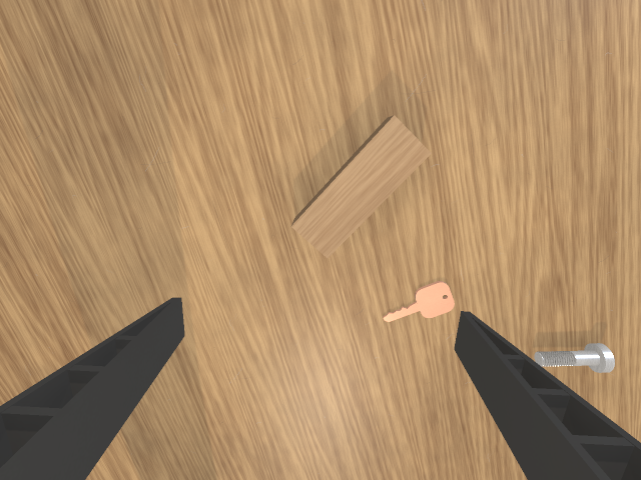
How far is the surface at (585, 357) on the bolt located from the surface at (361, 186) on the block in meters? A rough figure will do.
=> 0.23 m
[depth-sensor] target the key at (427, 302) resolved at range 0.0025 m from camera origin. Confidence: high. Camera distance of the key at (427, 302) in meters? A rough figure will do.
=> It looks closer to 0.27 m, so I'd double-check that 0.0025 m.
